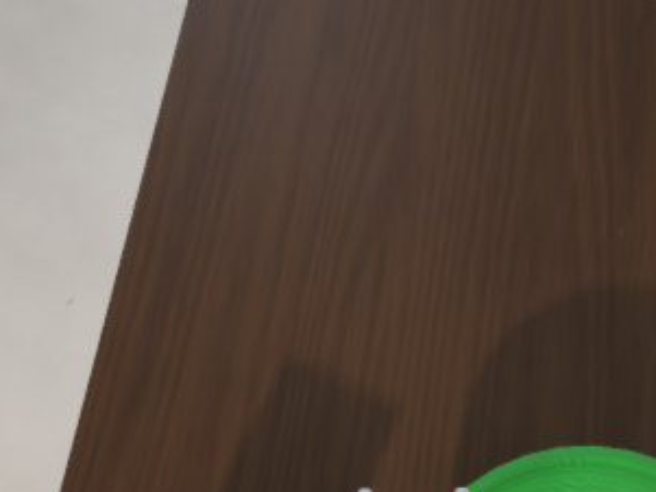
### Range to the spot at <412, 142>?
12.2 inches

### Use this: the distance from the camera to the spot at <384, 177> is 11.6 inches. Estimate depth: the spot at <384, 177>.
11.6 inches

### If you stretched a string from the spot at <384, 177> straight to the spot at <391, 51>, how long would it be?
2.3 inches

